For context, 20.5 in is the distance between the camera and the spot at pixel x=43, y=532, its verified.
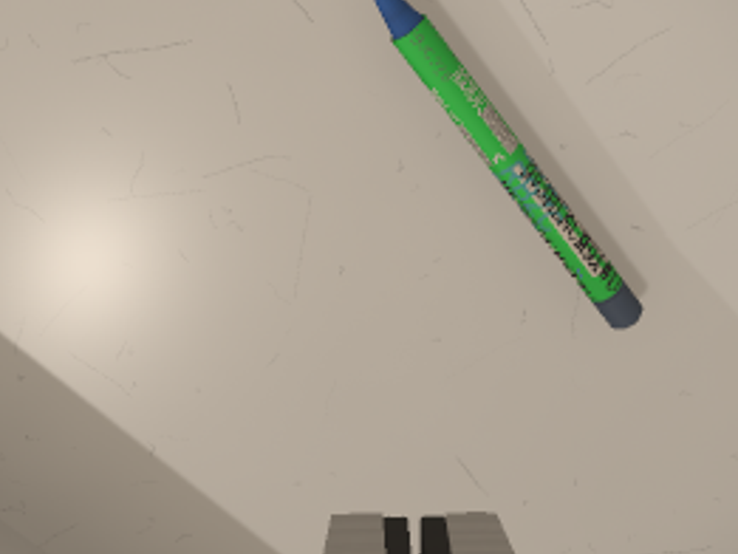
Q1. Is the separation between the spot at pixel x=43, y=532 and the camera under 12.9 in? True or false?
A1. False.

